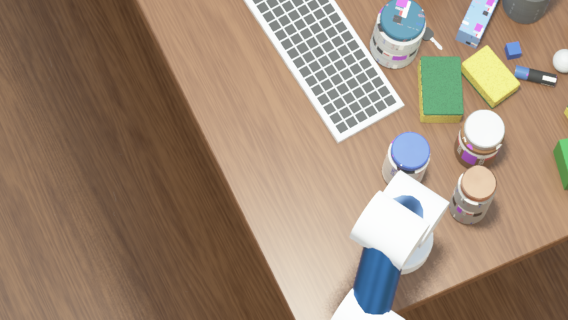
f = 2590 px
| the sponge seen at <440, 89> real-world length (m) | 0.11 |
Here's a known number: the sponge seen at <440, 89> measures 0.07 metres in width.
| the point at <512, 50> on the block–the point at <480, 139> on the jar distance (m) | 0.21 |
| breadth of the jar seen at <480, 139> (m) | 0.07 |
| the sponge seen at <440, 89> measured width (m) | 0.07 |
